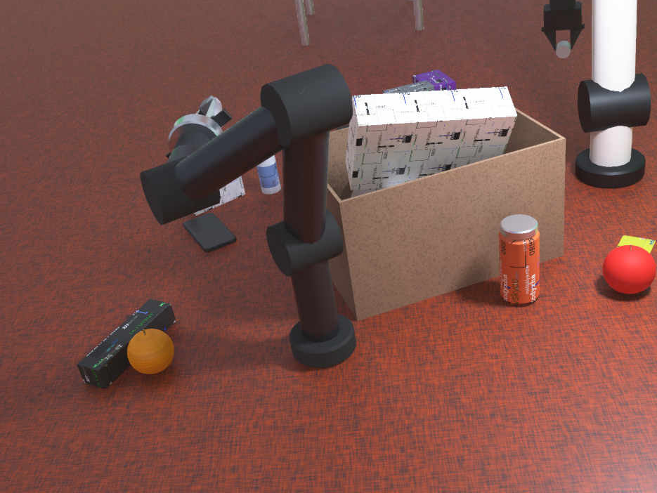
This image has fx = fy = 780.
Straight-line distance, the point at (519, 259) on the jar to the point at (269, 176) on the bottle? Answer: roughly 0.665 metres
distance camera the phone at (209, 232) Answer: roughly 1.567 metres
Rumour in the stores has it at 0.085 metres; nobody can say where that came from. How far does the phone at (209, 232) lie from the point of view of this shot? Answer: roughly 1.567 metres
